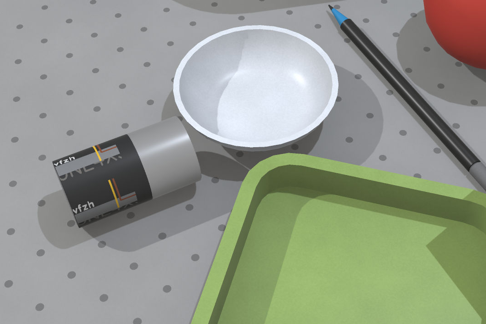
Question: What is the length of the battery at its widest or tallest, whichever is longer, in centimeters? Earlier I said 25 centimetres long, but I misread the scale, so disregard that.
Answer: 6.1 centimetres.

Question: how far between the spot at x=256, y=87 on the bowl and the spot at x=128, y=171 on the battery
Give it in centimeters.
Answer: 9.6 centimetres.

